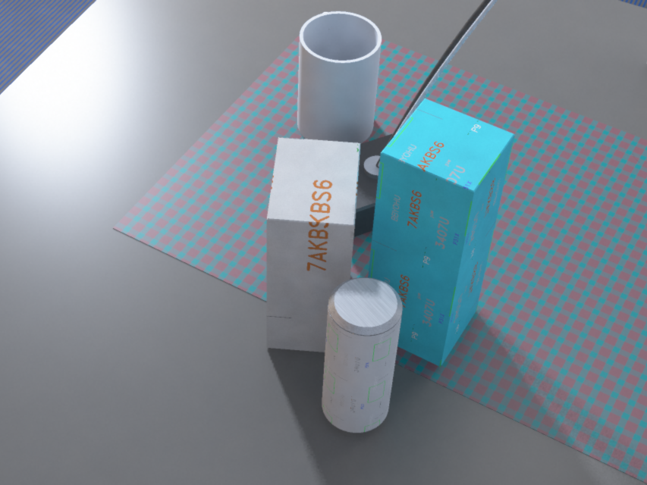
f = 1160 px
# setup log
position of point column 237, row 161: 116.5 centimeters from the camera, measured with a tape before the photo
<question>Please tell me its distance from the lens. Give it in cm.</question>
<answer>116.5</answer>
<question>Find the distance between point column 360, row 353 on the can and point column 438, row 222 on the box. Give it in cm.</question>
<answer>11.6</answer>
